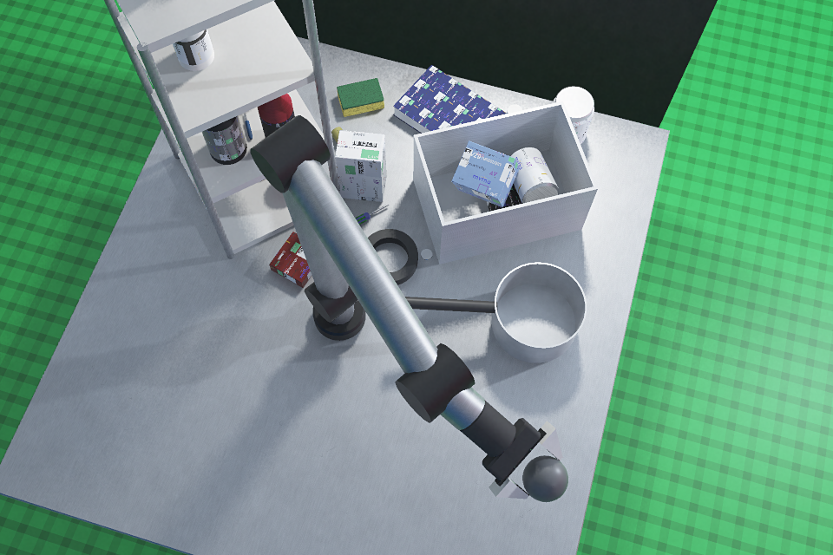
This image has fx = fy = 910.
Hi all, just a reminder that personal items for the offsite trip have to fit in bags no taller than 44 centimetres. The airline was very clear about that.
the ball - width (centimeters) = 6
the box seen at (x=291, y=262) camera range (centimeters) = 179
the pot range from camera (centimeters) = 177
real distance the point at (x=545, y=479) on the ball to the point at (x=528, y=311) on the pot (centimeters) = 52
